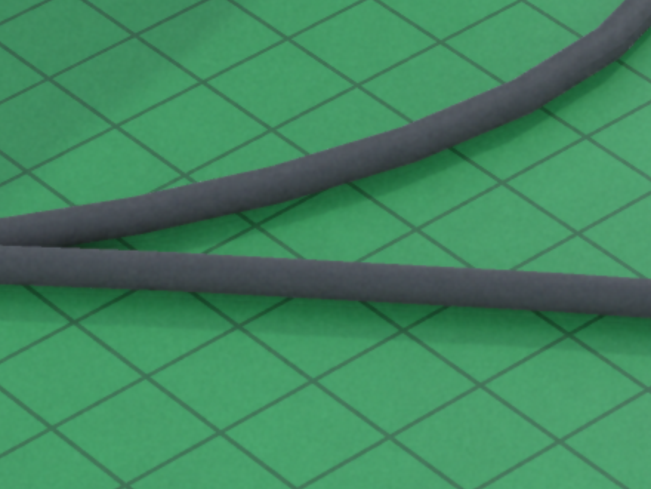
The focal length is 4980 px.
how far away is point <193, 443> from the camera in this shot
52.3 cm
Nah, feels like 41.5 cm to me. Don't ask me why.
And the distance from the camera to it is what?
52.3 cm
